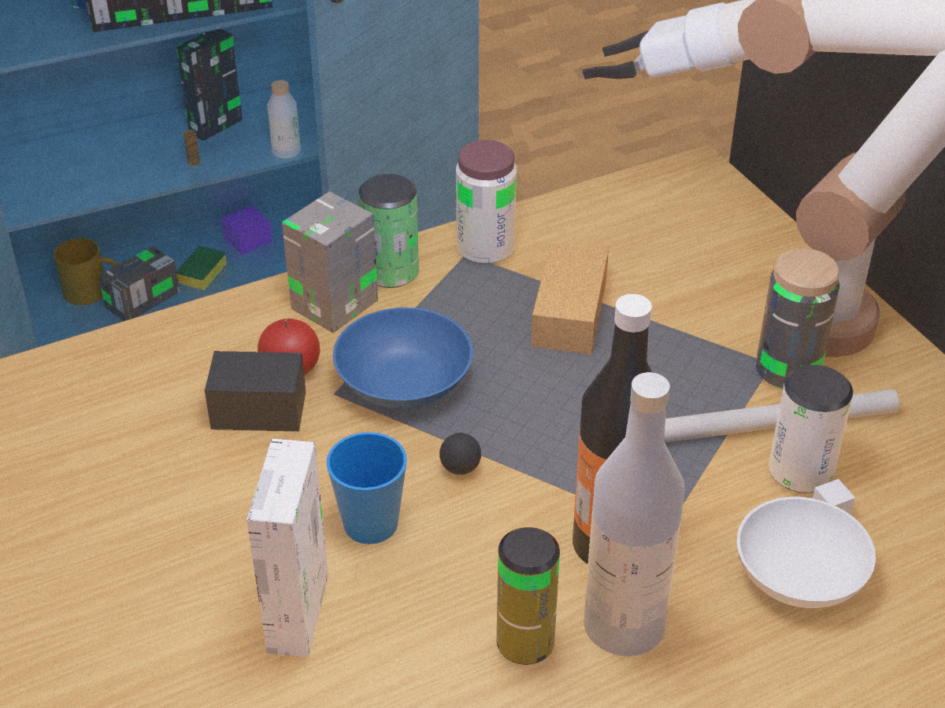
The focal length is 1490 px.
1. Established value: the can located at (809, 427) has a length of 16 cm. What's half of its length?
Going by the figure you gave, it's 8 cm.
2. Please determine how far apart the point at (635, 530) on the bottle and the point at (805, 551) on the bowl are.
34 cm
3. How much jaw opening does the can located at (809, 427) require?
8 cm
